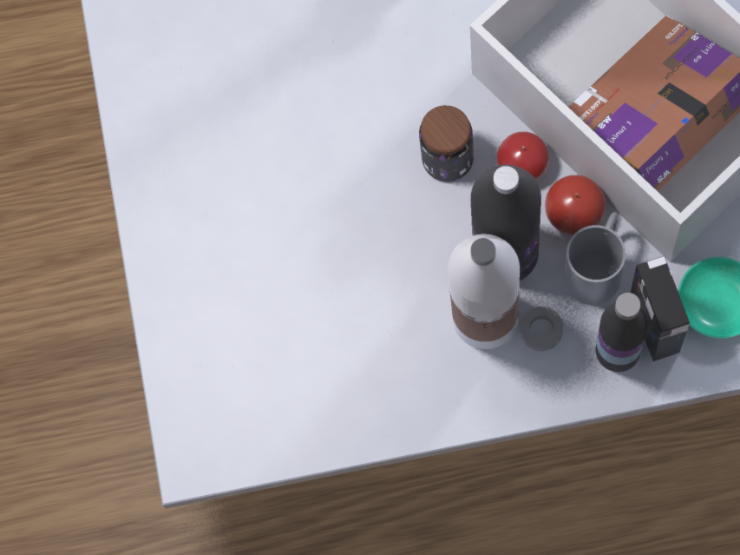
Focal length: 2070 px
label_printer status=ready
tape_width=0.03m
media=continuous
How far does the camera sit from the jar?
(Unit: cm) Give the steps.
True size ≈ 6.8 cm
Edges: (420, 144), (472, 141)
Size in pixels = √((472 − 420)² + (144 − 141)²) = 52 px
Depth = focal length × true size ÷ size in pixels = 2070 × 6.8 ÷ 52 = 270.7 cm
